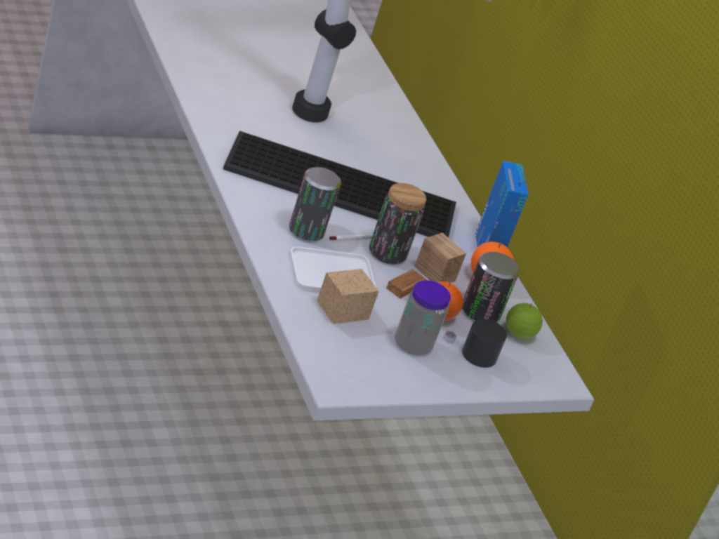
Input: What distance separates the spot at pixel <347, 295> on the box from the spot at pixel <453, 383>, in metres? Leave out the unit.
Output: 0.23
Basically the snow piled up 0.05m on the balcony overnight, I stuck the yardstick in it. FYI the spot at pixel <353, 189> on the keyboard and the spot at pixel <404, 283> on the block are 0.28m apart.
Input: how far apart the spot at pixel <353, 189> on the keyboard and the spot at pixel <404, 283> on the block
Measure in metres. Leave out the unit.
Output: 0.28
